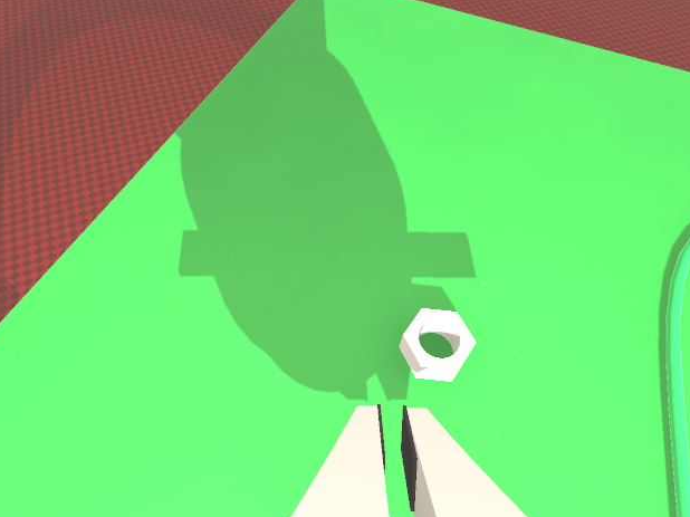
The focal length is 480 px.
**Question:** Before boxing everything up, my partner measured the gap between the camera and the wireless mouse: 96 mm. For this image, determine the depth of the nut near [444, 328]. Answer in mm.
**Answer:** Approximately 153 mm.

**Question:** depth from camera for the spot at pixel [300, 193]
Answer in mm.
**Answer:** Approximately 188 mm.

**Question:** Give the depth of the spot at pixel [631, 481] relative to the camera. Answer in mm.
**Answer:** Approximately 135 mm.

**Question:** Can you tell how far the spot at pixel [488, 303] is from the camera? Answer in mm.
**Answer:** Approximately 164 mm.

